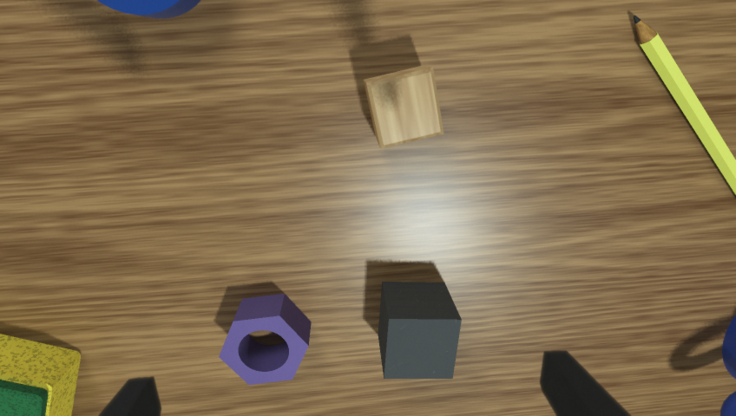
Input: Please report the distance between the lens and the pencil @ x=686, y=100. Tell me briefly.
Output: Its depth is about 19.3 cm.
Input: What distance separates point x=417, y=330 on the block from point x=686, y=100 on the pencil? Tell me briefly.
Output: Approximately 16.1 cm.
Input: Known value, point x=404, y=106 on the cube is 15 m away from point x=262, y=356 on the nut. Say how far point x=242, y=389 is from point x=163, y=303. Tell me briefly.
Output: Straight line: 6.7 cm.
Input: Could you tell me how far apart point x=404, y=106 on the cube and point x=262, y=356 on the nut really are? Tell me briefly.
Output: 15 m can't be right. It looks like about 14.9 cm.
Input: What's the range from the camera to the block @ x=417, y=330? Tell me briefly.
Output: Close to 19.5 cm.
